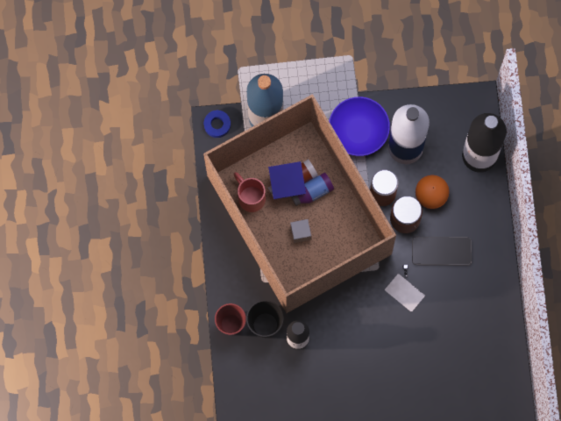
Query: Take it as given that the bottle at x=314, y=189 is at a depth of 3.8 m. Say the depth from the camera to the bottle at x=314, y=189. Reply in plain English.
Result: The depth is 3.8 m.
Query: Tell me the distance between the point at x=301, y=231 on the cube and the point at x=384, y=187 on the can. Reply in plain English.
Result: It comes to 0.2 m.
